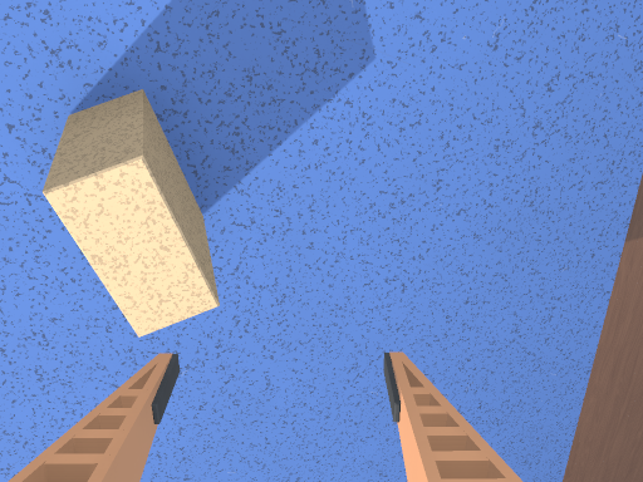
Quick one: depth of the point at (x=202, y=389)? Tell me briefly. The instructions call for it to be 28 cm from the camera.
Around 35.5 cm.

